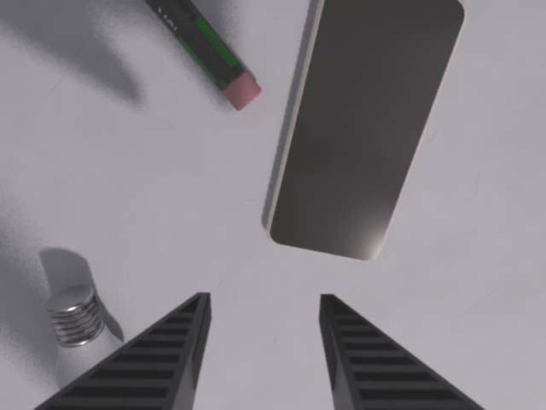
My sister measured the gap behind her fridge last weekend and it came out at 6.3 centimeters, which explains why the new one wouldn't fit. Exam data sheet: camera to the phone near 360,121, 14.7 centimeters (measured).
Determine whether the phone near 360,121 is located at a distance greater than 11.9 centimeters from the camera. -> Yes
